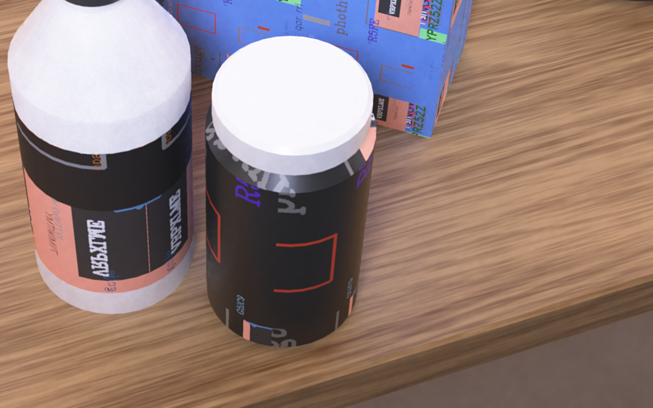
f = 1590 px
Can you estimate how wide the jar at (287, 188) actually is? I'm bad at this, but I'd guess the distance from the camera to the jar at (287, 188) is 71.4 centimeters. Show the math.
Depth ≈ 60.2 cm
Edges: (205, 191), (369, 191)
Size in the image = 369 − 205 = 164 px
Real size = depth × size in the image / focal length = 60.2 × 164 / 1590 = 6.2 cm
